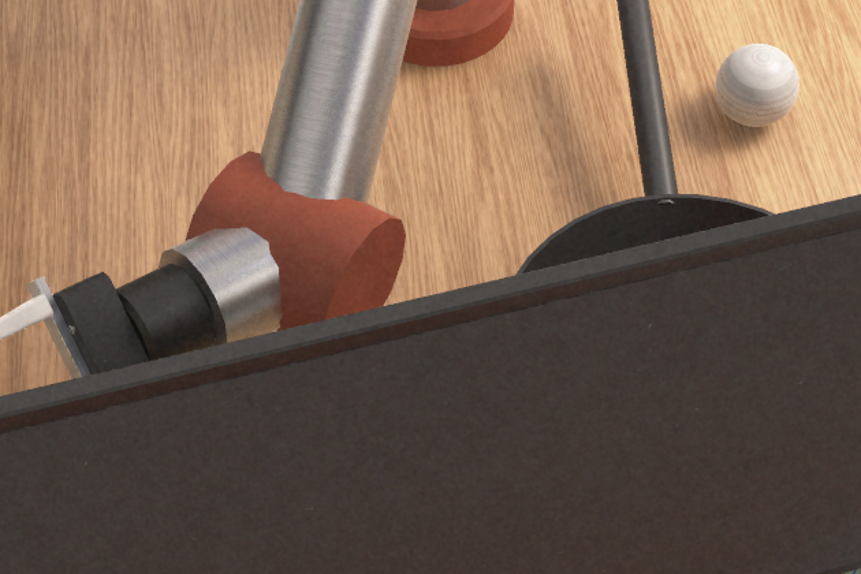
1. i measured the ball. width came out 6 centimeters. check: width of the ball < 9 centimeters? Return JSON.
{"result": true}
